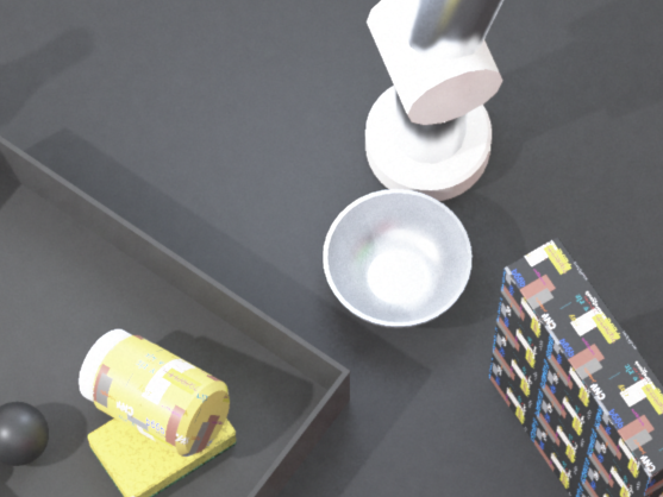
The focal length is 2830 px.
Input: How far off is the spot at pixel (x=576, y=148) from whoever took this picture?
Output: Approximately 264 centimeters.
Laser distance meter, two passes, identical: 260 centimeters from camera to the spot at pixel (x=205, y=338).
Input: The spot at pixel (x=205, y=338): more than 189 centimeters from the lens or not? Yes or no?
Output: yes
